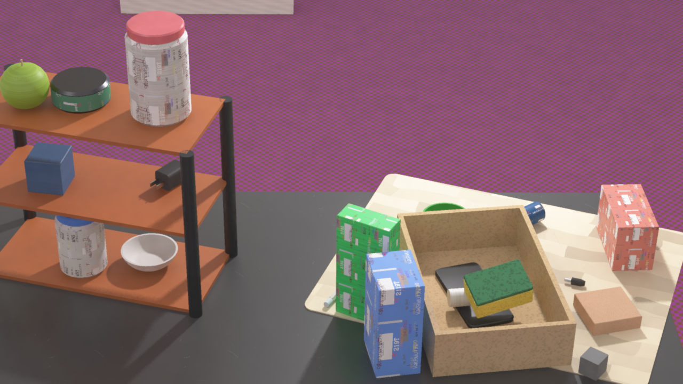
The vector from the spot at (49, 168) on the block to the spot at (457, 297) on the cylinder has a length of 63 cm.
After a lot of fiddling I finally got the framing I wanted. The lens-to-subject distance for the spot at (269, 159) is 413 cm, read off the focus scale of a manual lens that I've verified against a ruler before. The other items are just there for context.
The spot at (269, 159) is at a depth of 413 cm.
